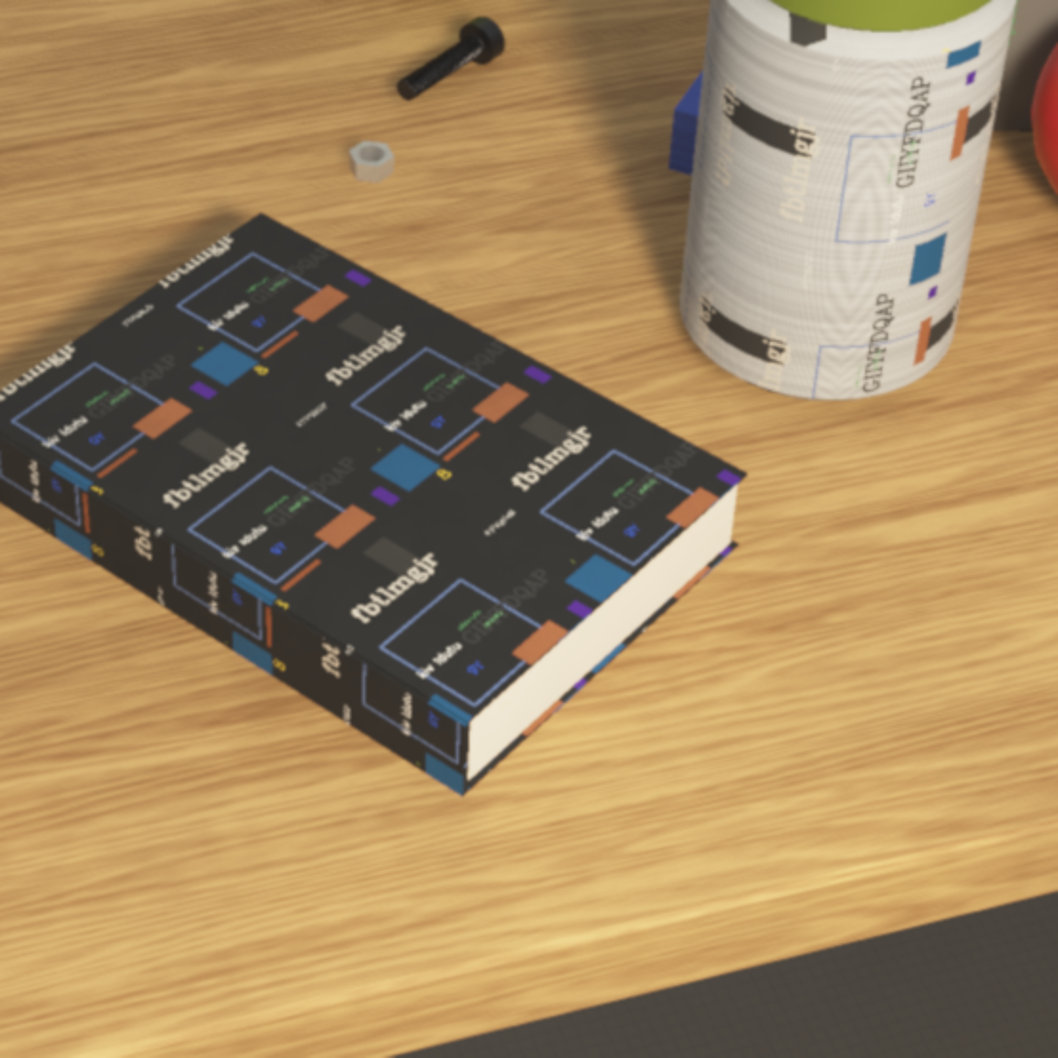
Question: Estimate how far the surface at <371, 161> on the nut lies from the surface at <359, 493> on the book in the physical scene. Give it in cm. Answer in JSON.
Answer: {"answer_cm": 19.1}

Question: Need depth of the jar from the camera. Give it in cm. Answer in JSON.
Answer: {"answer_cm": 79}

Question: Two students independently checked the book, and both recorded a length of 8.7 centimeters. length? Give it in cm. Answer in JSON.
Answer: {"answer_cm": 8.7}

